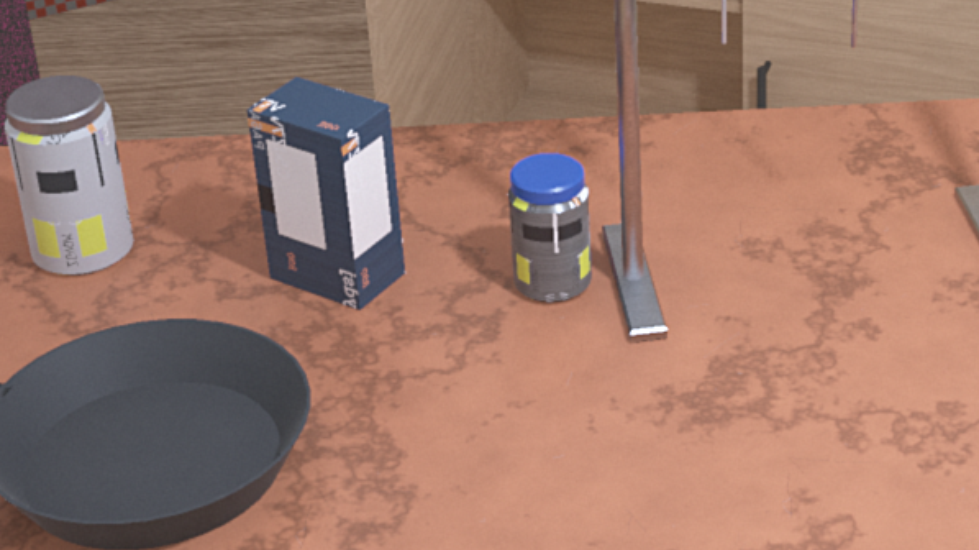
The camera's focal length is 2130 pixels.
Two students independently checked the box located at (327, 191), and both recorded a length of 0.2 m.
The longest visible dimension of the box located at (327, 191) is 0.2 m.
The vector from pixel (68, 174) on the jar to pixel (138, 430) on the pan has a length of 0.3 m.
